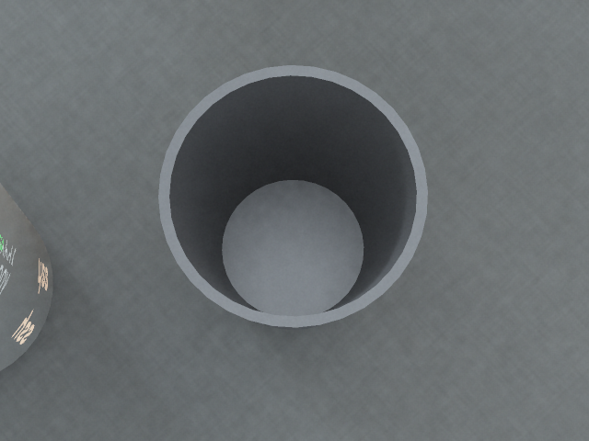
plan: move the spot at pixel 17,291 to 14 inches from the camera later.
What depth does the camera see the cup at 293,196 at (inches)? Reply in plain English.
About 20.4 inches.
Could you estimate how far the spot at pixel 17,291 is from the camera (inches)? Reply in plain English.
Close to 17.9 inches.
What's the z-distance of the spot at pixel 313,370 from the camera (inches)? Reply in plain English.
Its depth is about 20.1 inches.
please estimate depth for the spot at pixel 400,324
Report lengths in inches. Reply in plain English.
It's roughly 20.2 inches from the lens.
